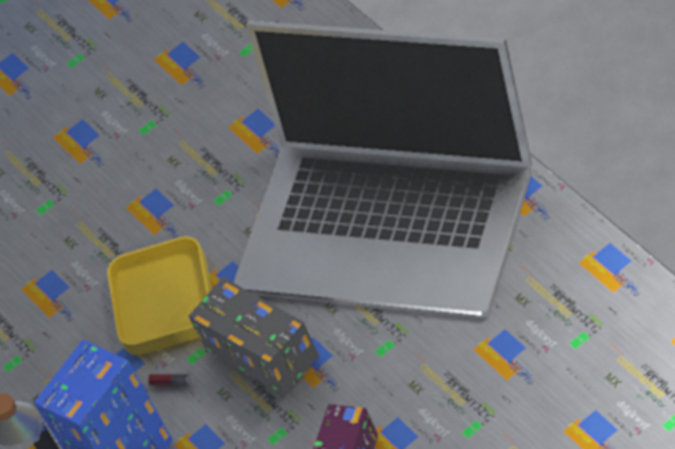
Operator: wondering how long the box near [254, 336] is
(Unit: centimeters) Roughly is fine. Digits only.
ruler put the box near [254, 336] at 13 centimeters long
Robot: 13
